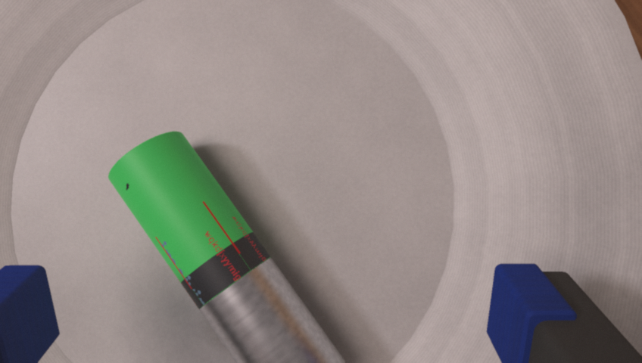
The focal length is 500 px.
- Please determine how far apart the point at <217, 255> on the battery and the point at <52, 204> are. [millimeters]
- Approx. 57mm
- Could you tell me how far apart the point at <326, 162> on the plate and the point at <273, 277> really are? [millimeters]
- Approx. 34mm
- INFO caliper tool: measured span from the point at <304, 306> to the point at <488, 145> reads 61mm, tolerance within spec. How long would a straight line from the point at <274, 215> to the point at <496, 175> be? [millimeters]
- Approx. 58mm
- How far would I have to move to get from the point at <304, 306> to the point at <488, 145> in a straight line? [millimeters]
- 61mm
